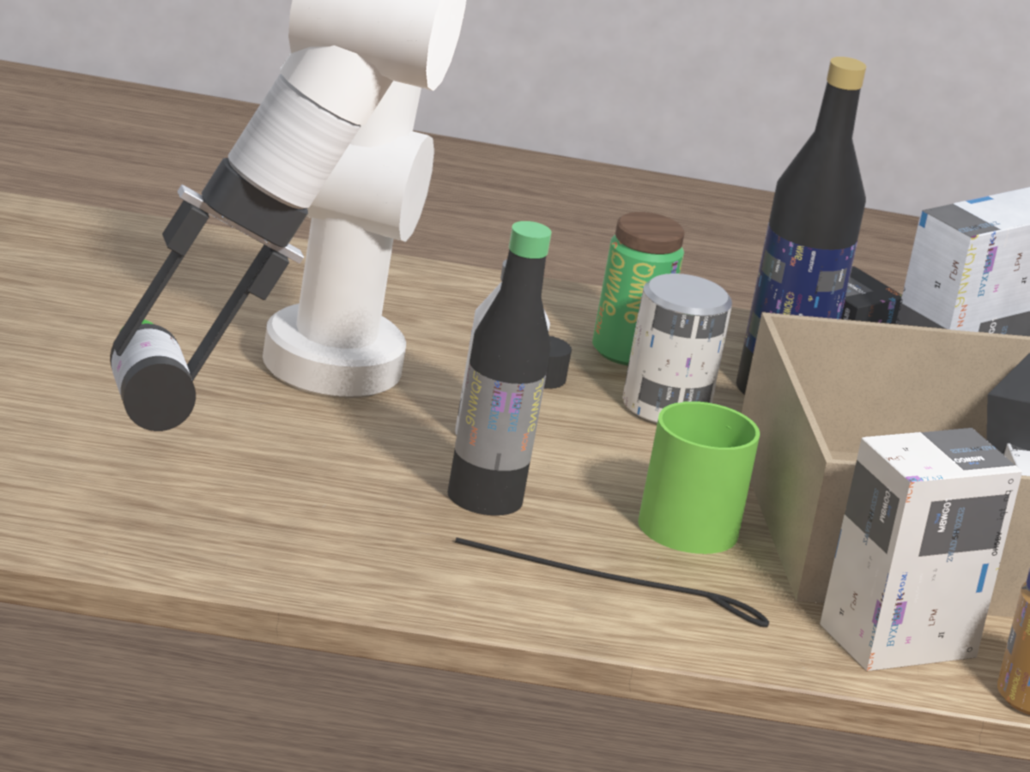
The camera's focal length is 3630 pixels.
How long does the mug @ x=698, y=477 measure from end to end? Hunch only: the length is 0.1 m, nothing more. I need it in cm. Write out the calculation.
Distance ~ 282.9 cm
Edges: (684, 550), (713, 404)
Size in pixels = sqrt((713 - 684)**2 + (550 - 404)**2) = 149 px
Physical size = distance * size in pixels / focal length = 282.9 * 149 / 3630 = 11.6 cm
